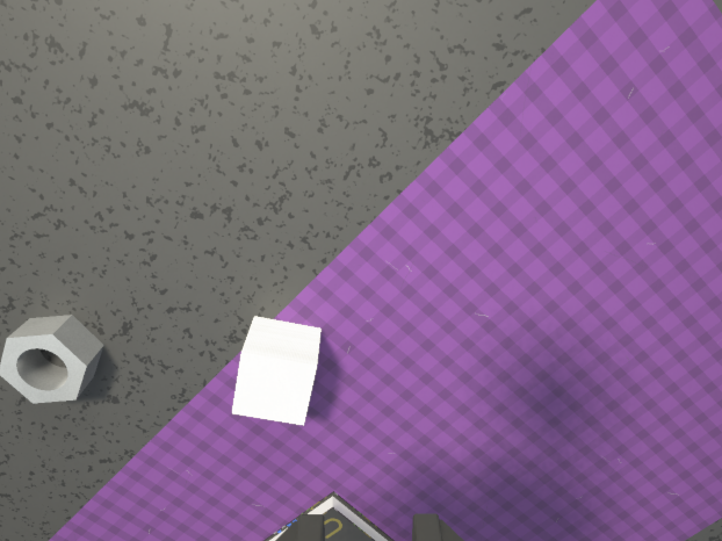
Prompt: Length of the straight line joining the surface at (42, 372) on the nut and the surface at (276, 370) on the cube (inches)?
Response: My estimate is 4.3 in.

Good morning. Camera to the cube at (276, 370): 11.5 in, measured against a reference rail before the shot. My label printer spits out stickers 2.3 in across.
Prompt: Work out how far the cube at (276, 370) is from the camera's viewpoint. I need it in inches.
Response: The depth is 11.5 in.

